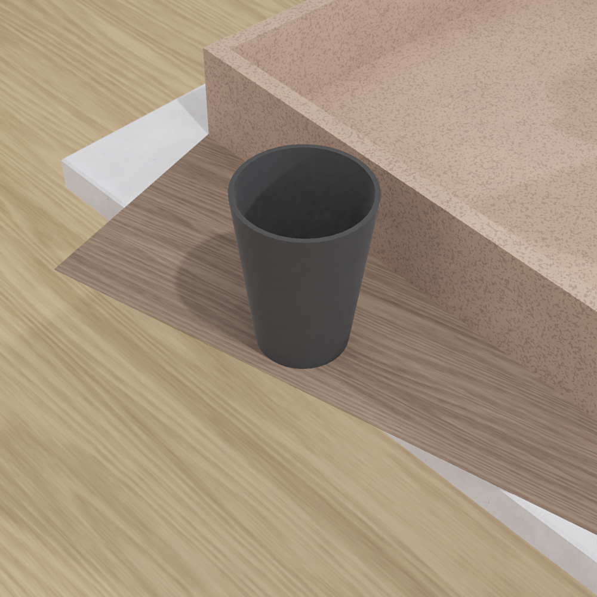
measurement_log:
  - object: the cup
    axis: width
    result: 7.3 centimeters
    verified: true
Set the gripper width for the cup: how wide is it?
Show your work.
True span ≈ 7.3 cm (given)
No estimate is needed, so the answer is 7.3 cm.
